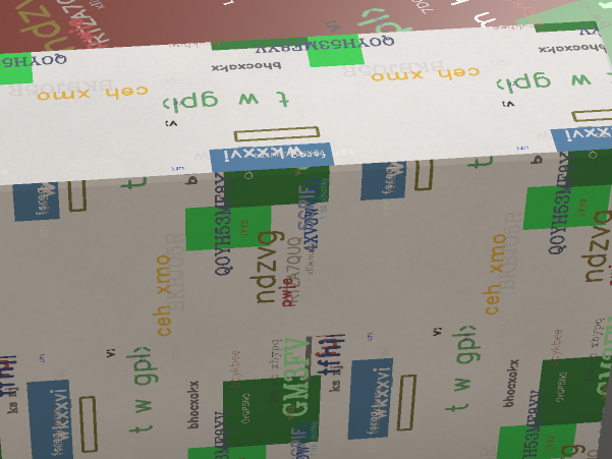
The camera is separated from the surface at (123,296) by 0.414 m.
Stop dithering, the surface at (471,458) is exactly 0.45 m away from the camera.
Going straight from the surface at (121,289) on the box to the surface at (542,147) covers 0.076 m.
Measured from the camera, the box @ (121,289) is 0.411 m away.
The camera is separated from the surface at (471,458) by 0.45 m.
